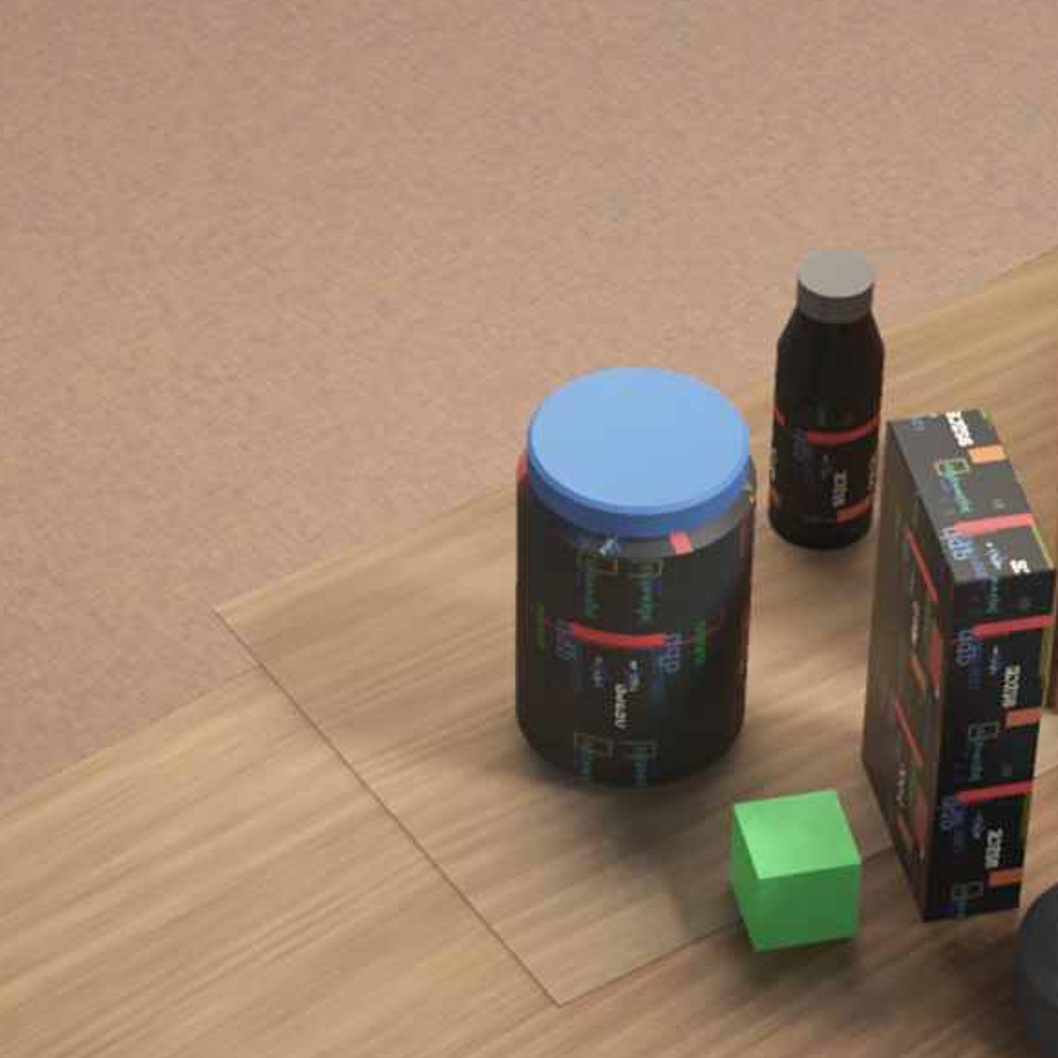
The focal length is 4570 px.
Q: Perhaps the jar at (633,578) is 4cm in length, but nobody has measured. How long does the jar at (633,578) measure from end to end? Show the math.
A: Depth ~ 169.2 cm
Opposite edges: (635, 368), (635, 786)
Apparent size = 786 - 368 = 418 px
Real size = depth * apparent size / focal length = 169.2 * 418 / 4570 = 15.5 cm
